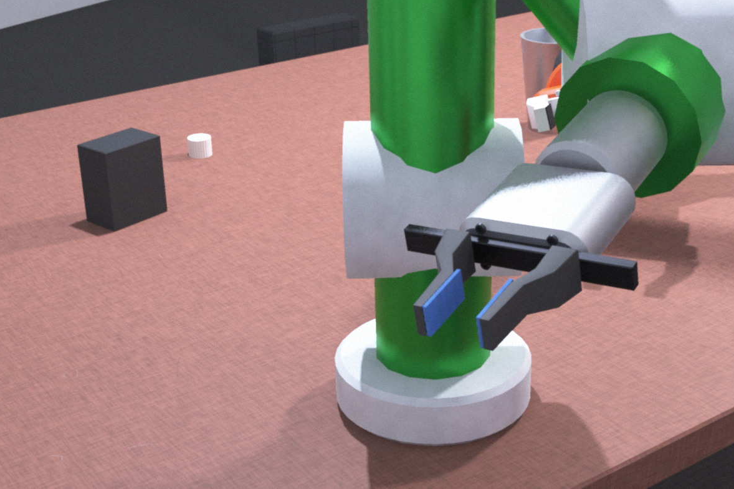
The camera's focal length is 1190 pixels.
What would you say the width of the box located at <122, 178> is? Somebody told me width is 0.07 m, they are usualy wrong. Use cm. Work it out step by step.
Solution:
Distance from the camera ≈ 110.7 cm
Edges: (82, 184), (163, 174)
Apparent span = sqrt((163 - 82)^2 + (184 - 174)^2) = 82 px
True span = distance from the camera * apparent span / focal length = 110.7 * 82 / 1190 = 7.6 cm
